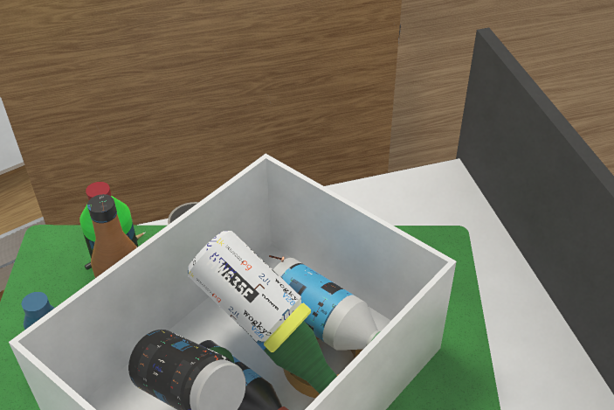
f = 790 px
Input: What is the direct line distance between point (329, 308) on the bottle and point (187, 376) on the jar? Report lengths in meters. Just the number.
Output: 0.212
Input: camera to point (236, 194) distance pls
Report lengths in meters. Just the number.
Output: 1.034
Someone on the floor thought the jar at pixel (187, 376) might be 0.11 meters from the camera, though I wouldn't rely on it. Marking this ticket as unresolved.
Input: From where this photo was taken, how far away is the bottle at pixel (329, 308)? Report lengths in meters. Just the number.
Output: 0.963
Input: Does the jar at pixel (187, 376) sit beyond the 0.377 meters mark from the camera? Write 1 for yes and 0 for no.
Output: 1
